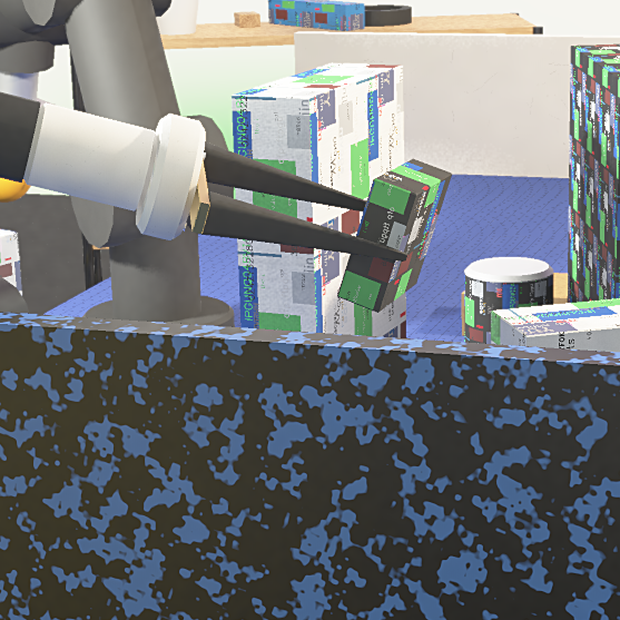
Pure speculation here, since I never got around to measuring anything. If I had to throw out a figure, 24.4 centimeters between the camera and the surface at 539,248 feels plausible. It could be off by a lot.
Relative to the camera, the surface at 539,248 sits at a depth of 205.5 centimeters.
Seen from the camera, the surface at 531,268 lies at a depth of 150.5 centimeters.
